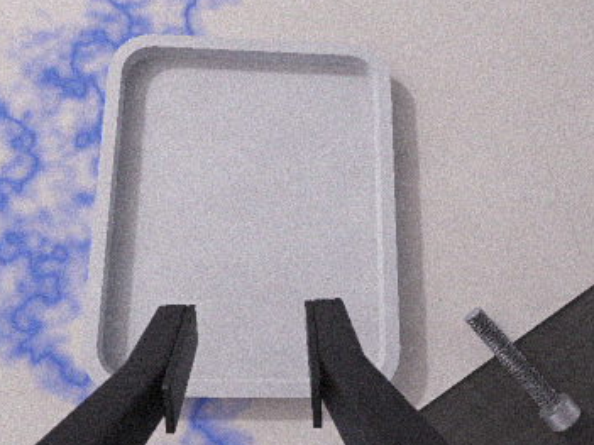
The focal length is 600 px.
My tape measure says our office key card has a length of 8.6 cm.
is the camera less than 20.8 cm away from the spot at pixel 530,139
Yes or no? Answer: No.
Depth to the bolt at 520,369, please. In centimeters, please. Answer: 21.9 cm.
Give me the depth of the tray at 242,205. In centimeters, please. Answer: 22.5 cm.
